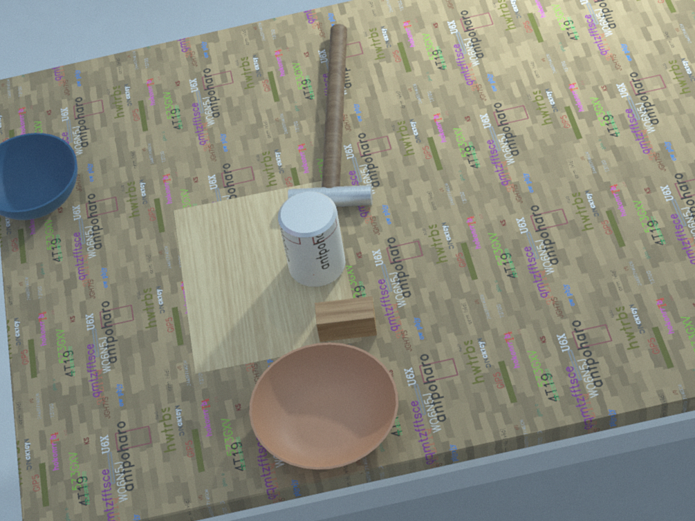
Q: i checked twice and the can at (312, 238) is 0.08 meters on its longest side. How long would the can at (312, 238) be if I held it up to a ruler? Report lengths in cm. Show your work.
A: Real size: about 8.0 cm (given)
So the length is 8.0 cm.
